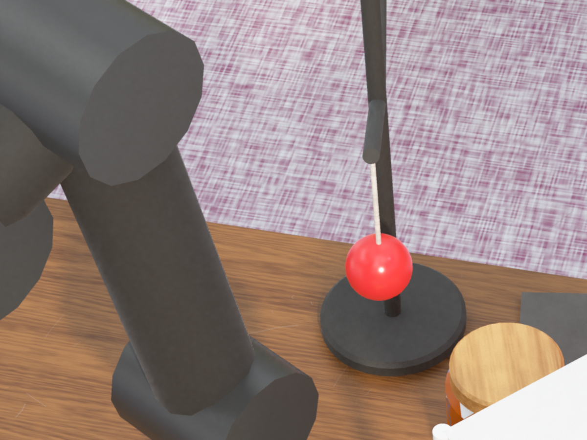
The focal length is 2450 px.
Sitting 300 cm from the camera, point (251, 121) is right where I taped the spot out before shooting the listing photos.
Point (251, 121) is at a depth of 300 cm.
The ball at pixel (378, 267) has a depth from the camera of 156.2 cm.
